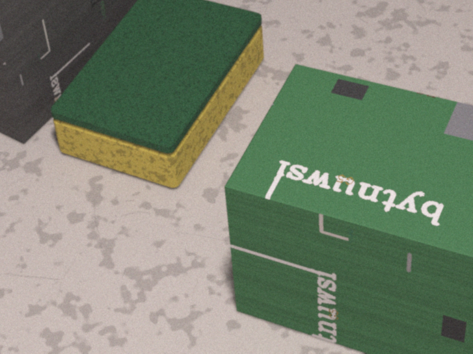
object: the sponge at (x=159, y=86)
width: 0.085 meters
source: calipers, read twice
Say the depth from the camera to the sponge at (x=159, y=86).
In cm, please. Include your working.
True span = 8.5 cm (given)
Edges: (102, 43), (220, 122)
Span in pixels = sqrt((220 - 102)^2 + (122 - 43)^2) = 142 px
Focal length: about 1200 px
Distance from the camera = focal length * true span / span in pixels = 1200 * 8.5 / 142 = 71.8 cm
